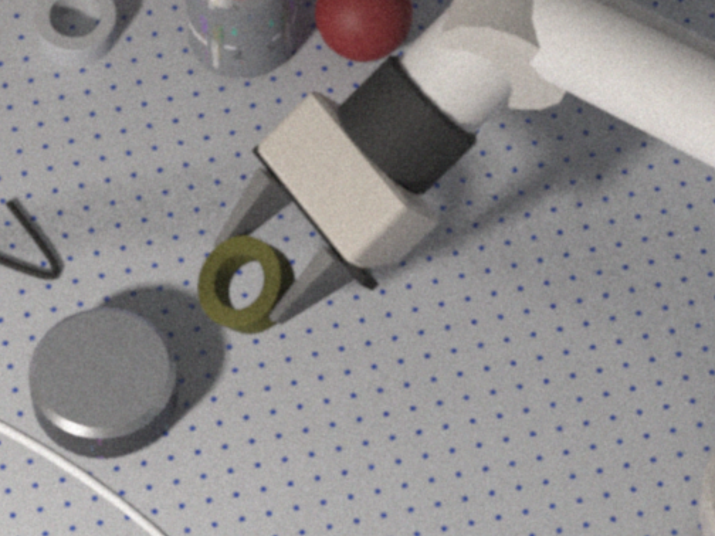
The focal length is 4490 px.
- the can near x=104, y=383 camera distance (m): 2.57
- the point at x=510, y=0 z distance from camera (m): 2.47
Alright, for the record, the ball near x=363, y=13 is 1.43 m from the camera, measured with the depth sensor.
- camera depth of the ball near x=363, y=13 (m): 1.43
